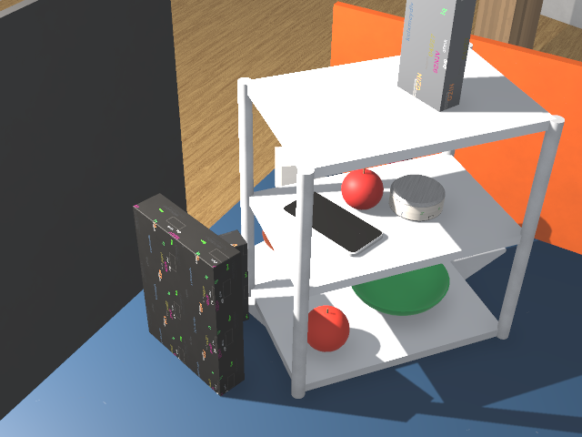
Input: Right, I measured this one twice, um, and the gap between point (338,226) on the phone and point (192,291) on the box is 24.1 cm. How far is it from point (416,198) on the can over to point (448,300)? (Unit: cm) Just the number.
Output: 25.3
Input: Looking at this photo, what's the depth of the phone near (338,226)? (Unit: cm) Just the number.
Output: 121.9
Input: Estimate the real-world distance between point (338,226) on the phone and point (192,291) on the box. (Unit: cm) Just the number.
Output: 24.1
